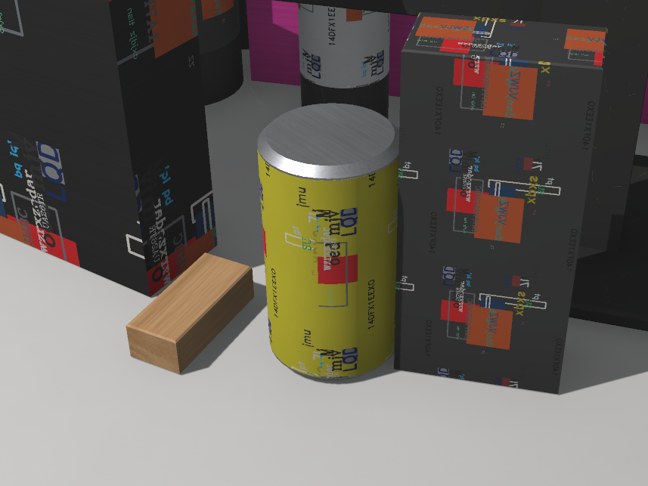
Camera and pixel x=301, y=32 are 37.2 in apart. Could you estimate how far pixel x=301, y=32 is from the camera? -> 37.2 in
